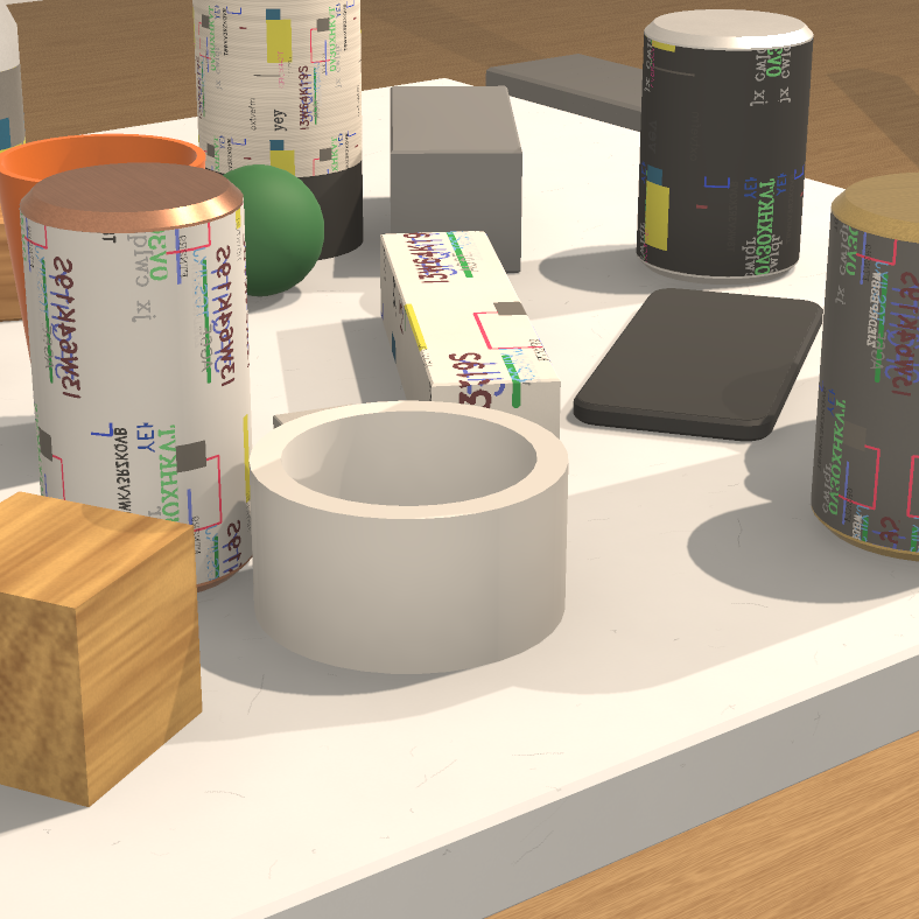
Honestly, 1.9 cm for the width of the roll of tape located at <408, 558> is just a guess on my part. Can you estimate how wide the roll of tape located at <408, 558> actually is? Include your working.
Depth: about 63.0 cm
Opposite edges: (252, 537), (566, 537)
Size in pixels = 566 - 252 = 314 px
Focal length: about 2170 px
Physical size = depth * size in pixels / focal length = 63.0 * 314 / 2170 = 9.1 cm
